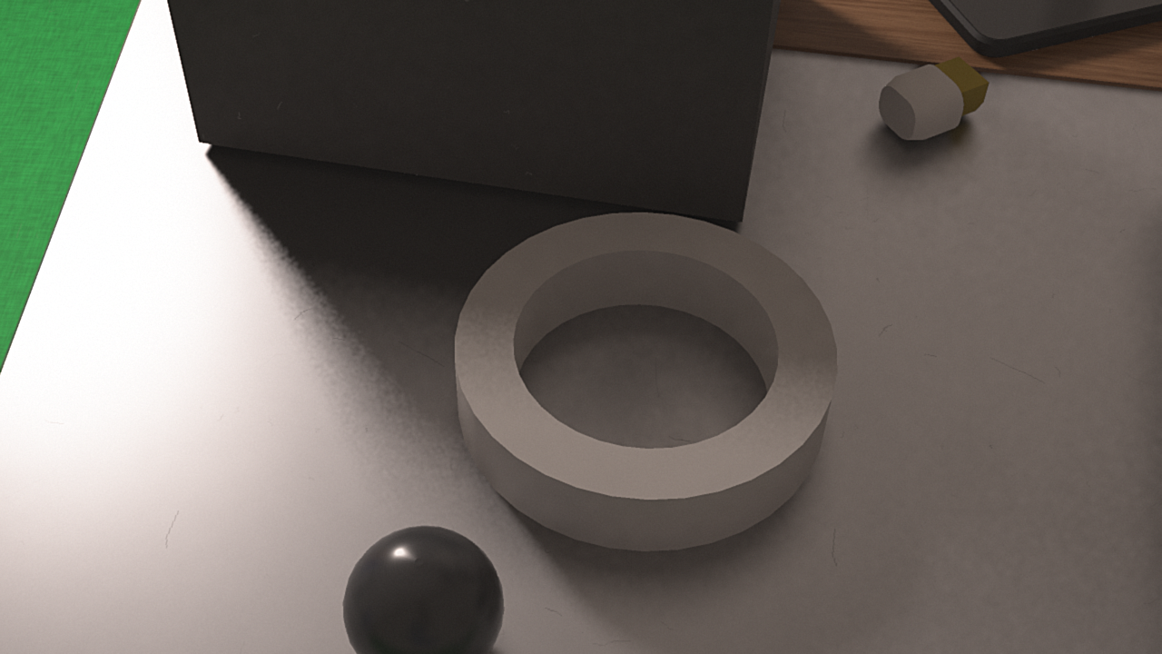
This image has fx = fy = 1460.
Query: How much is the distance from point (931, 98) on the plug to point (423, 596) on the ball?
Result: 11 inches
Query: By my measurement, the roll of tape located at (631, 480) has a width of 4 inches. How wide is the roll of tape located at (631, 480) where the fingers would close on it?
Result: 4 inches
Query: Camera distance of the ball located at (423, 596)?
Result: 13 inches
